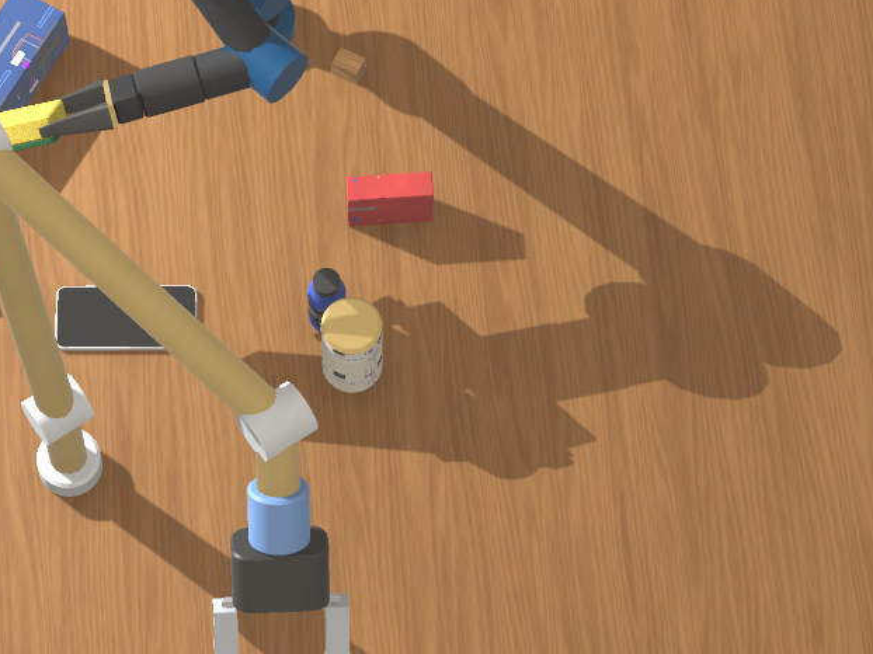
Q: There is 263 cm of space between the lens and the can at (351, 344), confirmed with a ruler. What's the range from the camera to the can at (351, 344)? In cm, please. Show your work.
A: Distance = 263.0 cm (given)
Answer: 263.0 cm
